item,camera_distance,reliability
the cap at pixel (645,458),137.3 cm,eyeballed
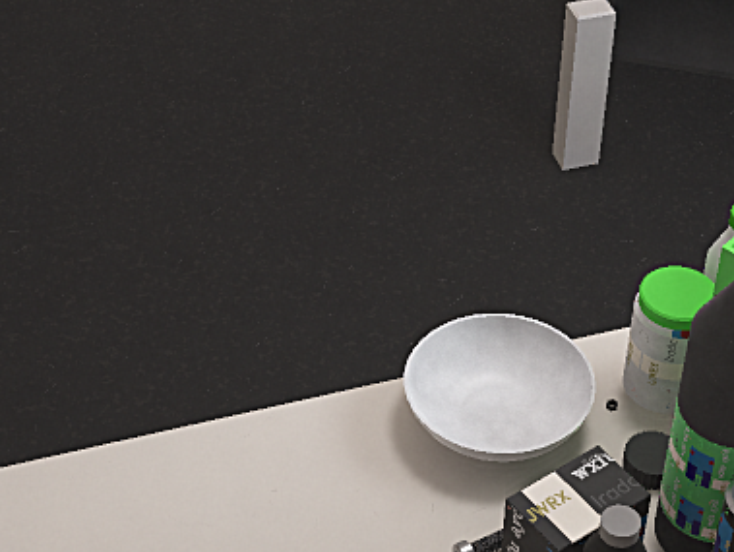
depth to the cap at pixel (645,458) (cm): 139.6
